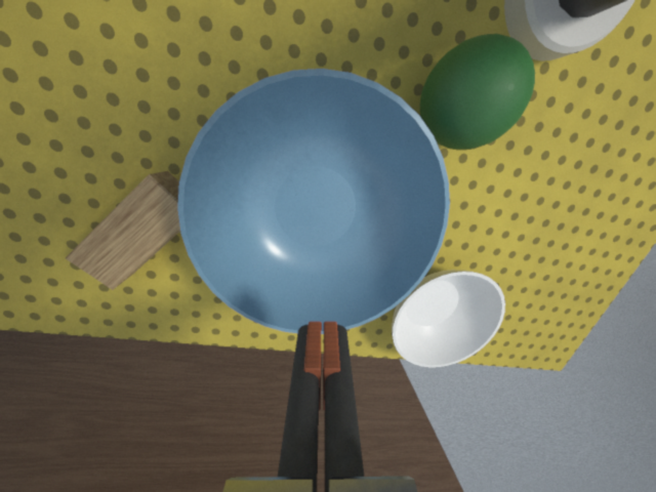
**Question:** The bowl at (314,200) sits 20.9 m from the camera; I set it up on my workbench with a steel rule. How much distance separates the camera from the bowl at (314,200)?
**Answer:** That 20.9 m doesn't fit this picture. I'd estimate 20.9 centimetres.

